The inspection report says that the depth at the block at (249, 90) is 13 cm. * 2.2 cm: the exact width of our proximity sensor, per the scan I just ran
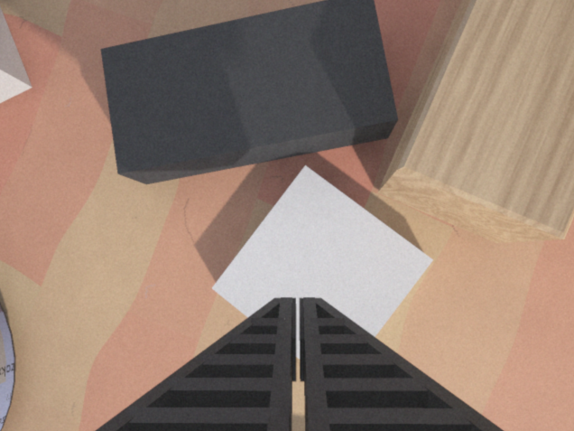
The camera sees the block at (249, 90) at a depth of 13 cm.
